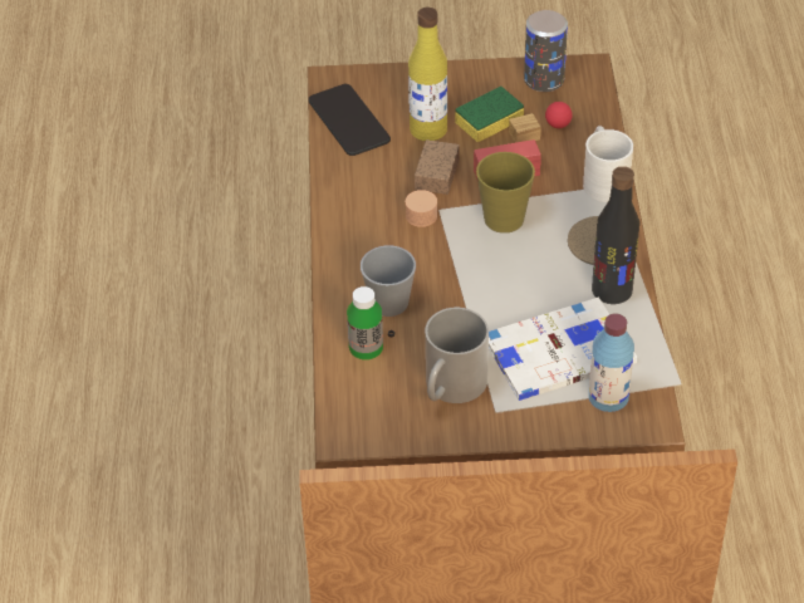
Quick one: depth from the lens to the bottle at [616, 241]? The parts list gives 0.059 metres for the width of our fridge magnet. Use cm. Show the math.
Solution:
Physical size ≈ 5.6 cm
Opposite edges: (597, 233), (637, 236)
Size in pixels = √((637 - 597)² + (236 - 233)²) = 40 px
Focal length ≈ 1860 px
Depth = focal length · physical size / size in pixels = 1860 · 5.6 / 40 = 260.4 cm
